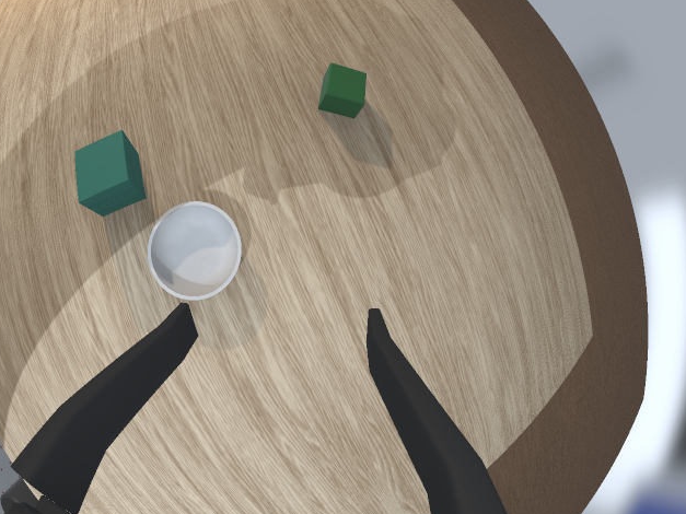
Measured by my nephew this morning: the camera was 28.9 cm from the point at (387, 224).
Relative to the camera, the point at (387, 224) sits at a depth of 28.9 cm.
